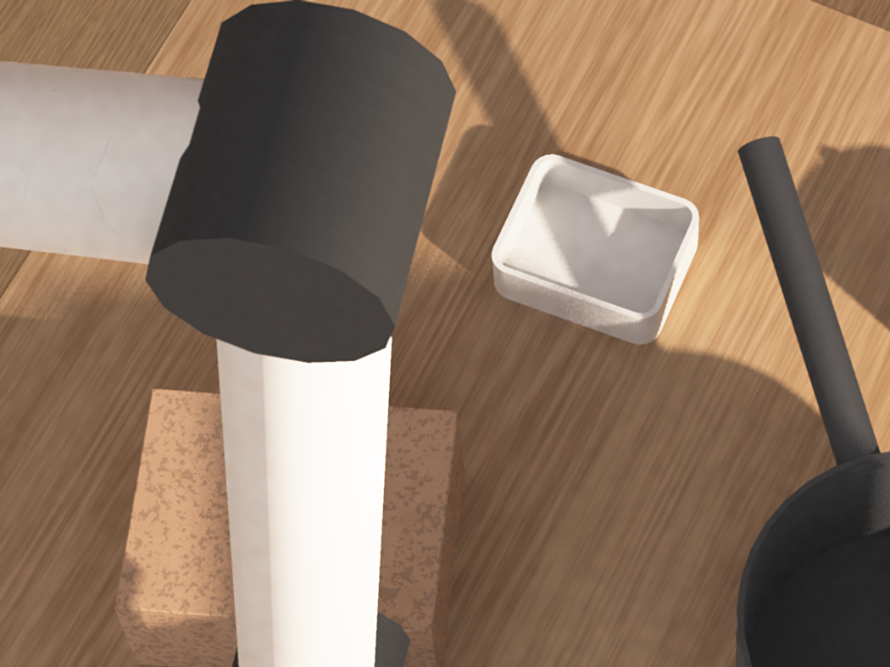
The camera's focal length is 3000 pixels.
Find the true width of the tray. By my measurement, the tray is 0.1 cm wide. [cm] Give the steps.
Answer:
0.1 cm can't be right, so I'll go by the picture.
Depth ≈ 155.2 cm
Edge pixels: (508, 217), (682, 279)
Apparent span = √((682 - 508)² + (279 - 217)²) = 185 px
Physical span = depth × apparent span / focal length = 155.2 × 185 / 3000 = 9.6 cm
